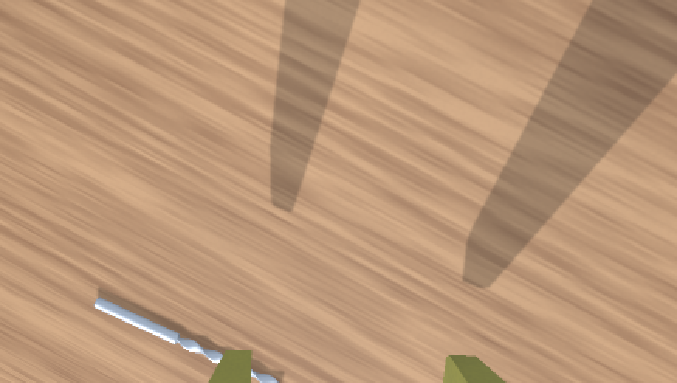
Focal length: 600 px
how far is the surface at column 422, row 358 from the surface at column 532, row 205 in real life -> around 0.046 m
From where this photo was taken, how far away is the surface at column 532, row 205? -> around 0.132 m
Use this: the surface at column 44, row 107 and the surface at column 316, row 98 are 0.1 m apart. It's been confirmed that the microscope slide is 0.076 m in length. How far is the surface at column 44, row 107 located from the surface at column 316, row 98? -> 0.1 m
